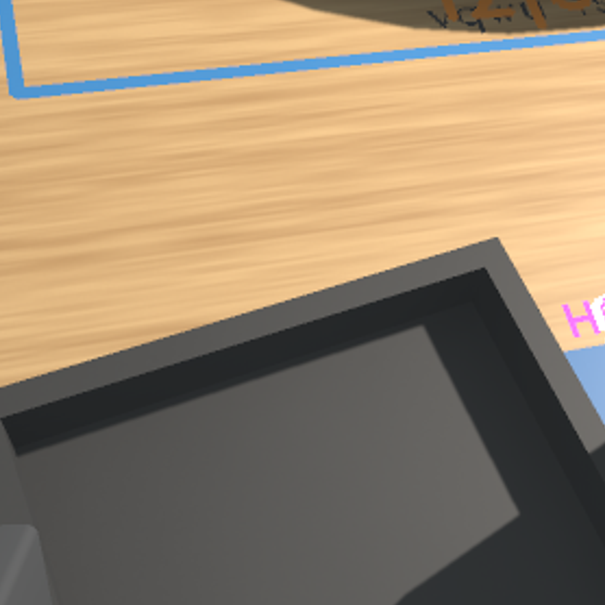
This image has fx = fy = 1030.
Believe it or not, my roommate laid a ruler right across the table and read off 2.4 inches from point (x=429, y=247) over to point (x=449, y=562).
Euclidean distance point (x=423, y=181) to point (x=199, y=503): 3 inches
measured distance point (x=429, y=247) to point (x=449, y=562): 2.4 inches
